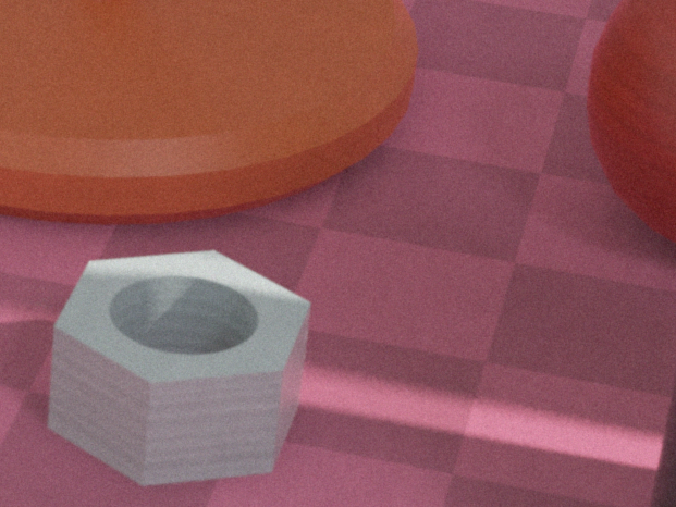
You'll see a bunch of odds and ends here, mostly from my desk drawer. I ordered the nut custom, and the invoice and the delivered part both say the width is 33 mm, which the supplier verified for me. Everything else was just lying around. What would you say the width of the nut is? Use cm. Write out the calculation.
Actual size ≈ 3.3 cm (from the question)
No estimate is needed, so the answer is 3.3 cm.
